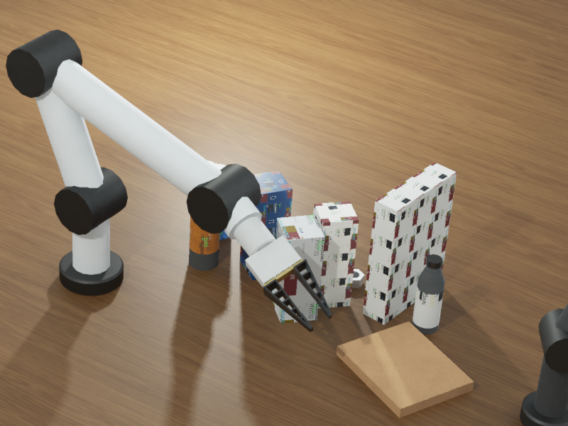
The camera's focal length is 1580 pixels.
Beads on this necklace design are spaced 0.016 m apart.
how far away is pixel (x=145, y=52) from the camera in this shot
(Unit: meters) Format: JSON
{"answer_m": 3.93}
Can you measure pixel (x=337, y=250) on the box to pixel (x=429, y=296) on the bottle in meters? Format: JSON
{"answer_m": 0.19}
